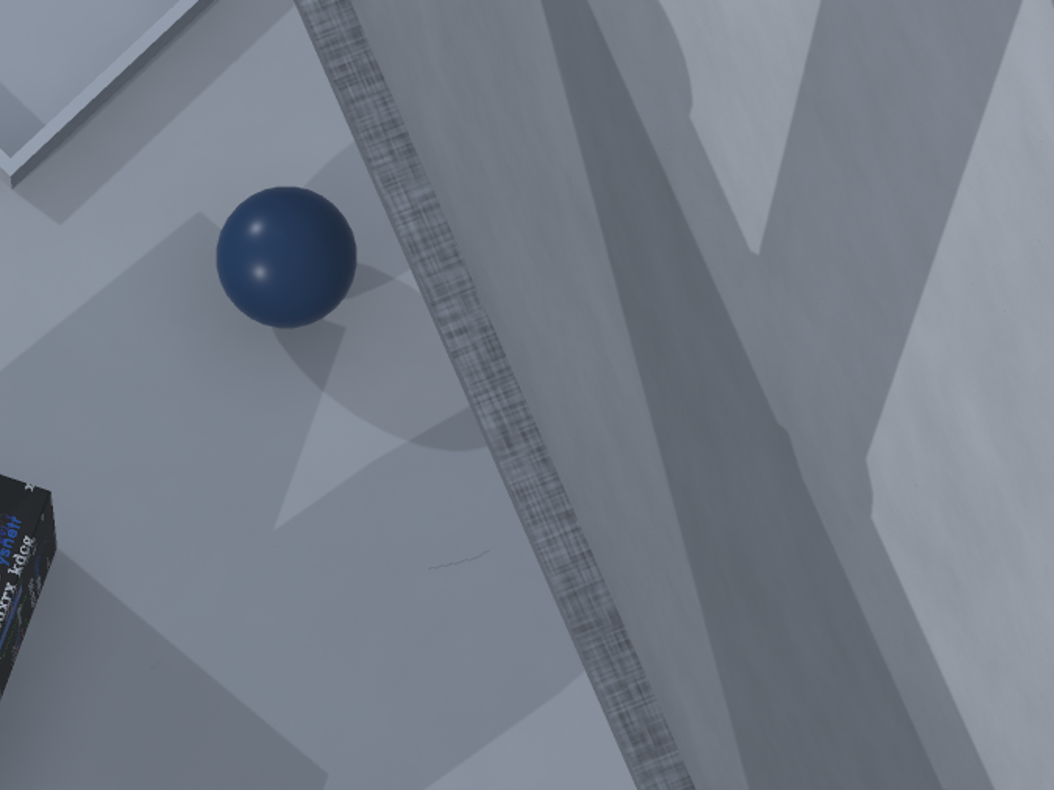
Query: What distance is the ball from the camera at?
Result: 1.8 m.
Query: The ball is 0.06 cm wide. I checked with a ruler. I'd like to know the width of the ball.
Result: About 0.06 m, going by the photo. Is 0.06 cm a typo?
